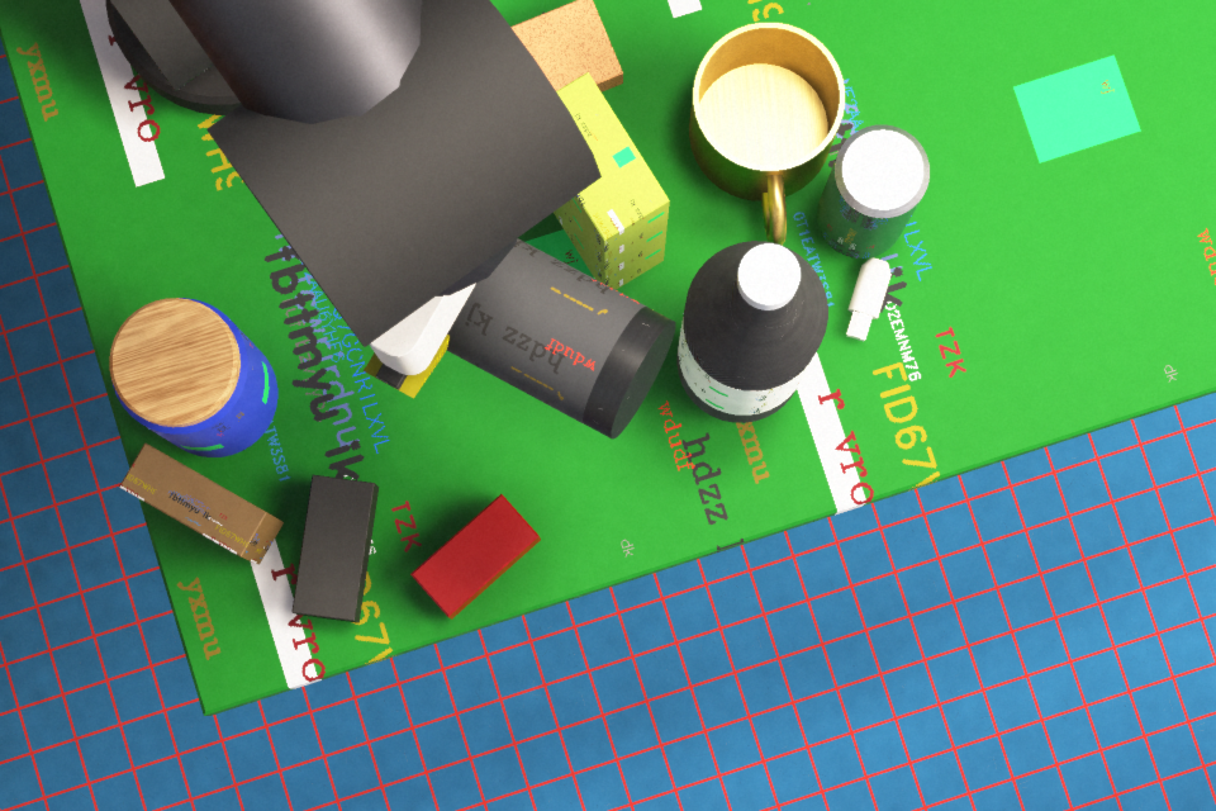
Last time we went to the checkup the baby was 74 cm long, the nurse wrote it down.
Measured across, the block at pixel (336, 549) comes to 4 cm.
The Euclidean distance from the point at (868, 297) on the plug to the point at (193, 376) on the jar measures 41 cm.
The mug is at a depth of 156 cm.
